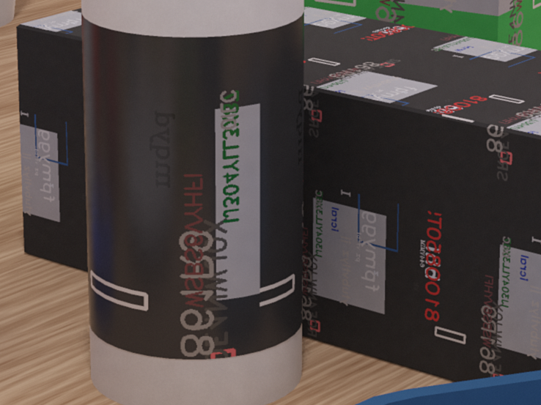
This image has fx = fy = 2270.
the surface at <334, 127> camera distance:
0.586 m
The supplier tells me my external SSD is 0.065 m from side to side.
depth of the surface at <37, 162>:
0.661 m
